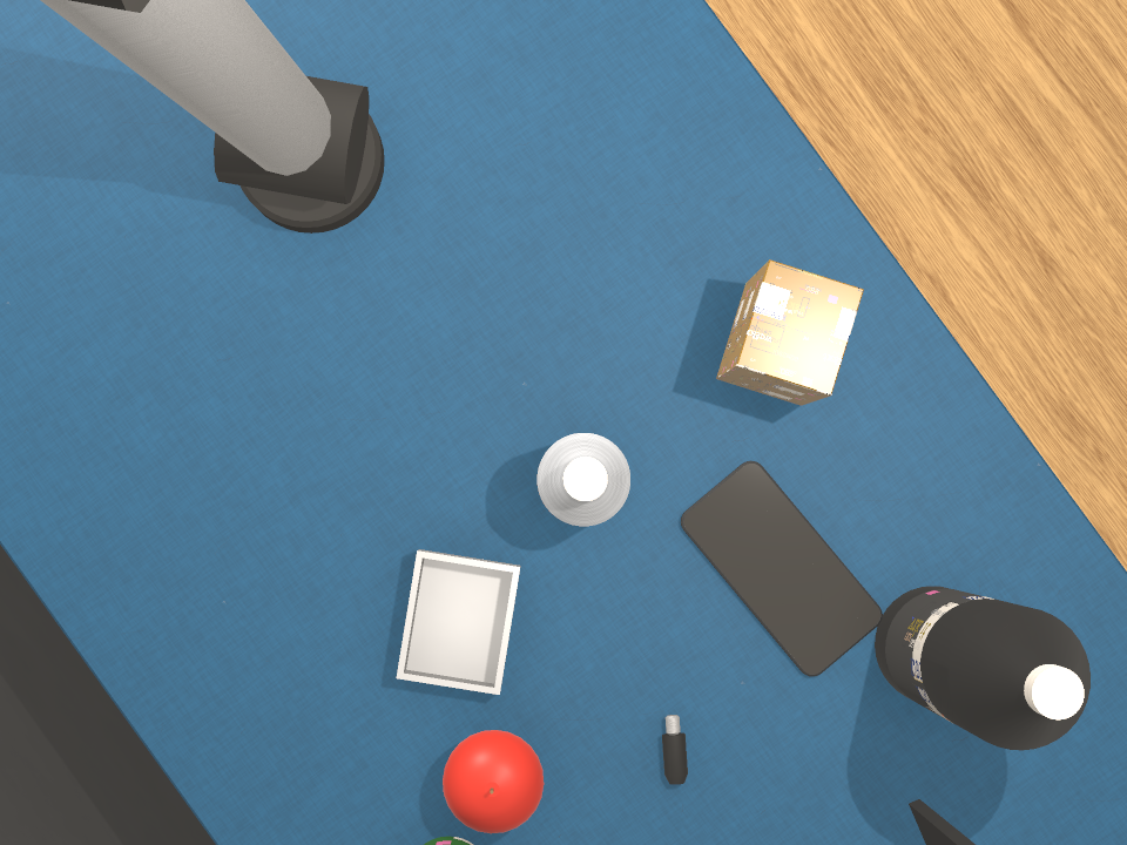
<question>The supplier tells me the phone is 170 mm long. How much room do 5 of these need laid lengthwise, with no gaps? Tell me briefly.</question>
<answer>Going by the figure you gave, it's 850 mm.</answer>
